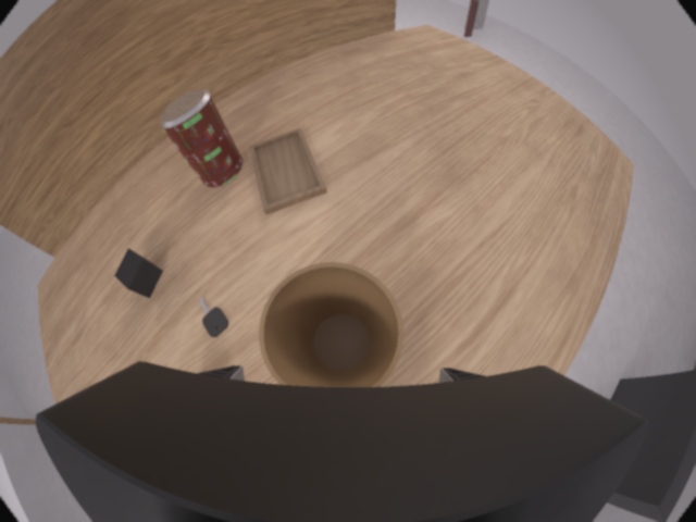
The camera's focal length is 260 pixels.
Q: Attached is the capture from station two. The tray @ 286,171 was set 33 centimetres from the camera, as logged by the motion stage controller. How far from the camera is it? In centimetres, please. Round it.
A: 33 centimetres
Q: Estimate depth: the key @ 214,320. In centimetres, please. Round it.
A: 26 centimetres
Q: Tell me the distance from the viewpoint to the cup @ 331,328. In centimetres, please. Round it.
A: 25 centimetres
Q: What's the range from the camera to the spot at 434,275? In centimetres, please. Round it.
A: 27 centimetres
